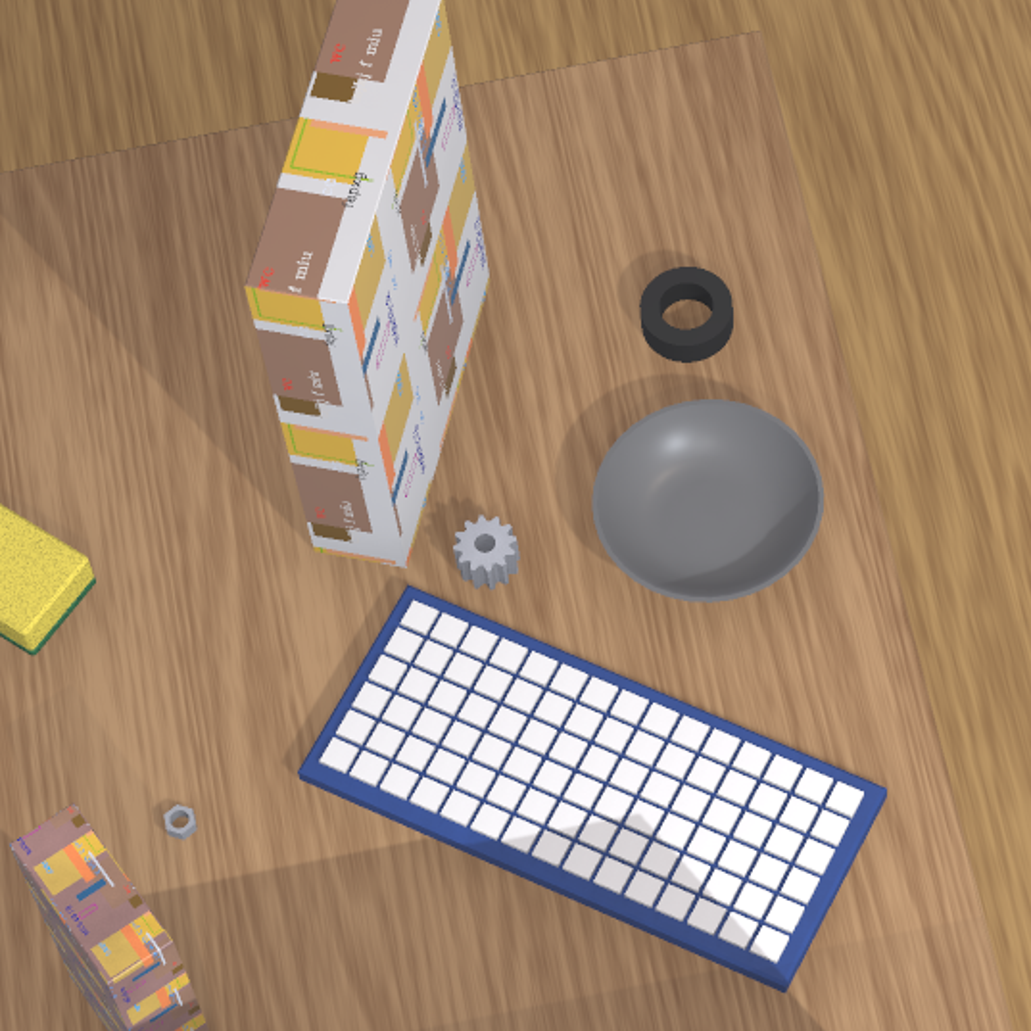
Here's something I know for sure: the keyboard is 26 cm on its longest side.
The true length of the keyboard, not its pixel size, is 26 cm.
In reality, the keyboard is 11 cm wide.
